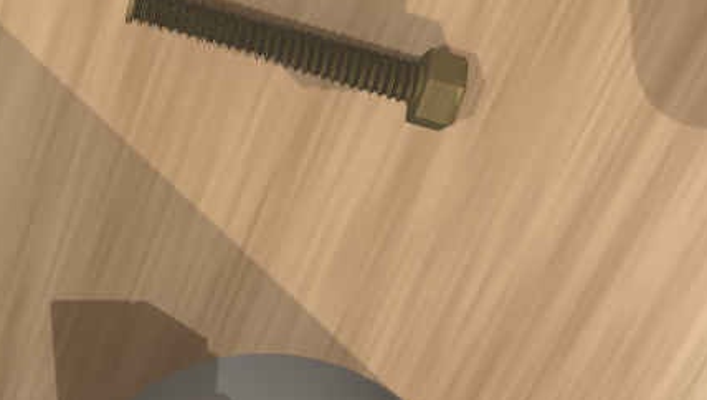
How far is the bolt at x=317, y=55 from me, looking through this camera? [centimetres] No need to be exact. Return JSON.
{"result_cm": 13}
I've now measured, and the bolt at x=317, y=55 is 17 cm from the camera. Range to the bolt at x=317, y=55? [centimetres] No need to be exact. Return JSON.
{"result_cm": 17}
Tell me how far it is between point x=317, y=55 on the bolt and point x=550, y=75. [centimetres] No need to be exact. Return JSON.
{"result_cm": 3}
